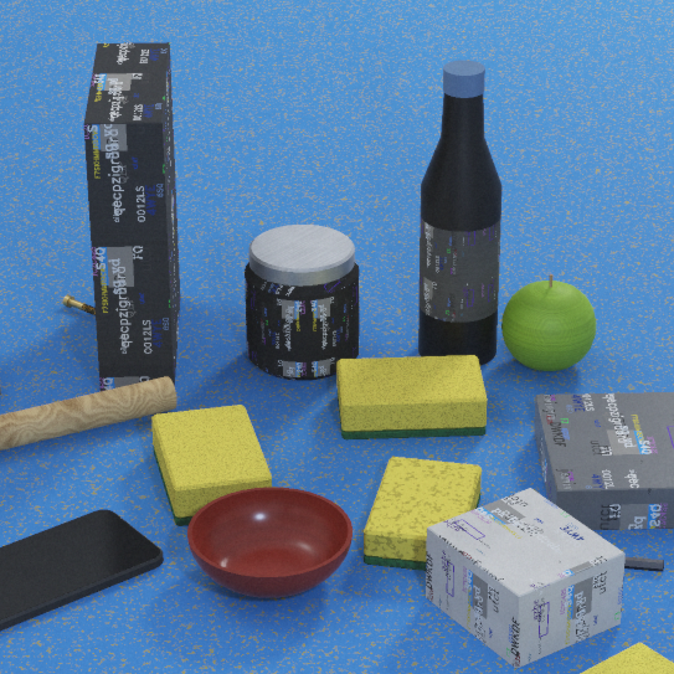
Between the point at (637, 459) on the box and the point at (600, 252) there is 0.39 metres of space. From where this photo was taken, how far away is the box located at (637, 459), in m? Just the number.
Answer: 1.62
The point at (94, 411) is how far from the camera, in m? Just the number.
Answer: 1.71
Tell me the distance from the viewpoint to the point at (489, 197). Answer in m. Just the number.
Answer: 1.74
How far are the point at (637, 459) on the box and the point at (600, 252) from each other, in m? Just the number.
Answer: 0.39
